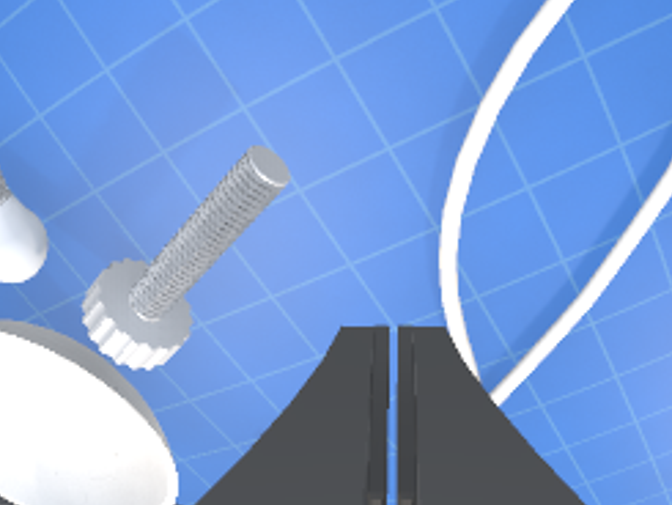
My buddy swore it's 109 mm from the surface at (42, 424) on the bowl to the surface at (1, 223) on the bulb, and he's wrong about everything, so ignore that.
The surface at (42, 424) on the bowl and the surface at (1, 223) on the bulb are 101 mm apart.
